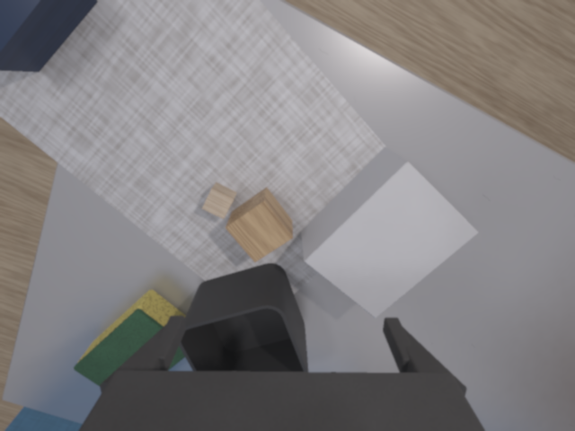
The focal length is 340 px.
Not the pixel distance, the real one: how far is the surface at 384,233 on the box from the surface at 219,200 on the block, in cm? 14.6 cm
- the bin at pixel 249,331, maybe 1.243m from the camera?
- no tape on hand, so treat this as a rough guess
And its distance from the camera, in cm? It's 38.3 cm away.
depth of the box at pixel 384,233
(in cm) 27.2 cm from the camera.
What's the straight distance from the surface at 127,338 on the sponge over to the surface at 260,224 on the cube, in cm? Straight line: 18.6 cm.
